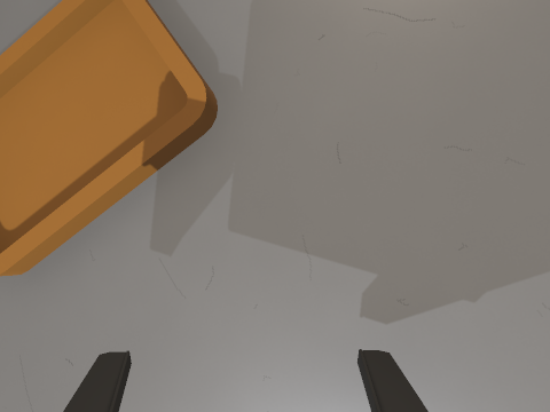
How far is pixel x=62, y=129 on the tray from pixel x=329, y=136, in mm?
105

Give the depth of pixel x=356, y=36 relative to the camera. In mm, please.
163

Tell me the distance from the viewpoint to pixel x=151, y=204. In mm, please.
171

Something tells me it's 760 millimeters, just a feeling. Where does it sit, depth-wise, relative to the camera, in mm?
171

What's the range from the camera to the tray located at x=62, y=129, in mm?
179

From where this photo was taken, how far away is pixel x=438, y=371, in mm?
147

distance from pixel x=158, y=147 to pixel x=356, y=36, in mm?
79

